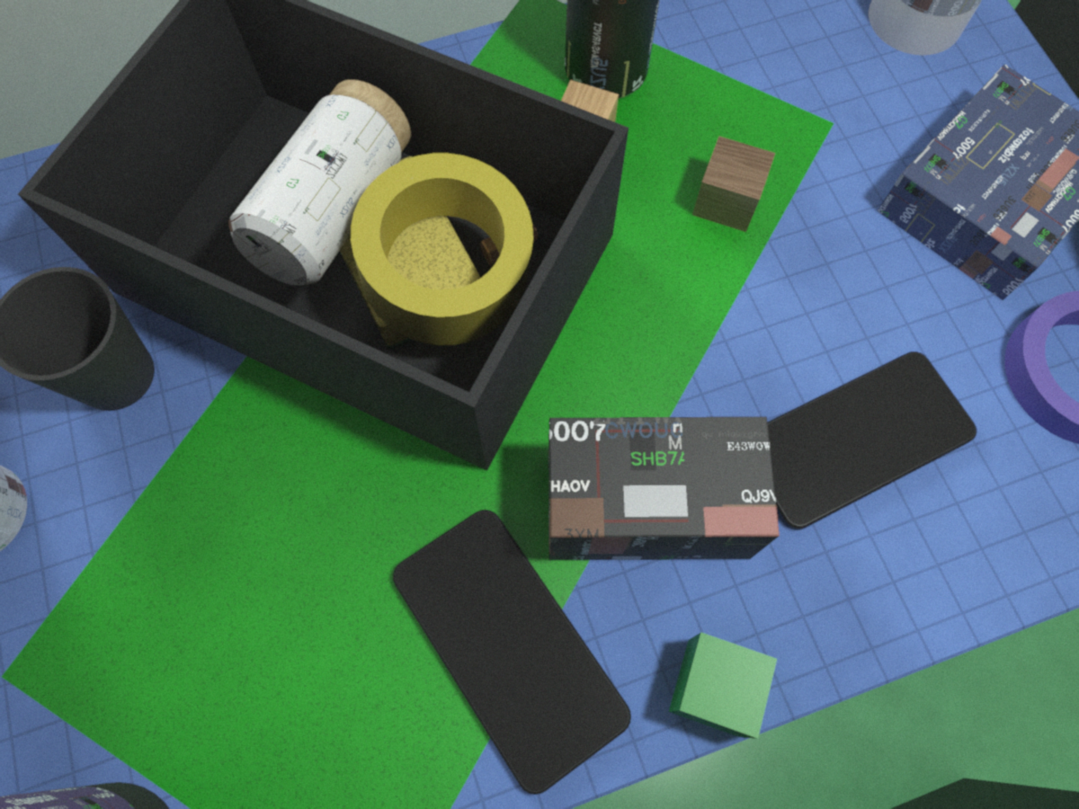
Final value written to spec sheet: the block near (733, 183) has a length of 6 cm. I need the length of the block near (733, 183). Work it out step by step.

Physical size ≈ 6.0 cm (your figure)
Answer: 6.0 cm
